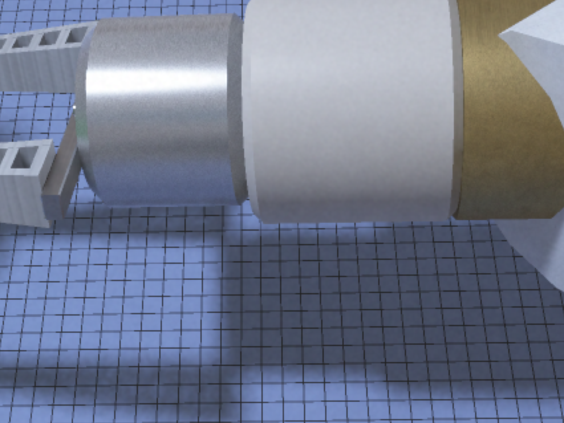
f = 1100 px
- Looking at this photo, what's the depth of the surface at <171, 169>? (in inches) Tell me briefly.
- 13.2 inches, roughly.
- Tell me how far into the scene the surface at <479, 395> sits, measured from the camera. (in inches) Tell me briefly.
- That's 17.5 inches.
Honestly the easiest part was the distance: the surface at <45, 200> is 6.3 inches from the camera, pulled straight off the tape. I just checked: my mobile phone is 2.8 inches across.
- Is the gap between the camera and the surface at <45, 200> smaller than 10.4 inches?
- yes
